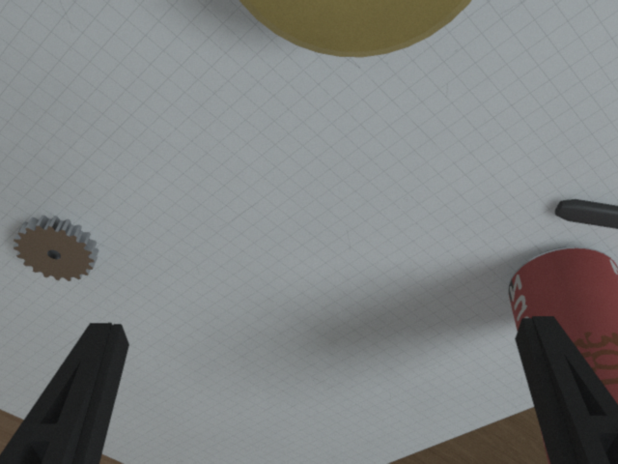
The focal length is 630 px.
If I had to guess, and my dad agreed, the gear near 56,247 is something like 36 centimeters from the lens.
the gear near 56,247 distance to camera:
31 centimeters
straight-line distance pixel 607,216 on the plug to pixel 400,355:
14 centimeters
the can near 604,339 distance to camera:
25 centimeters
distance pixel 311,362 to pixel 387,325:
6 centimeters
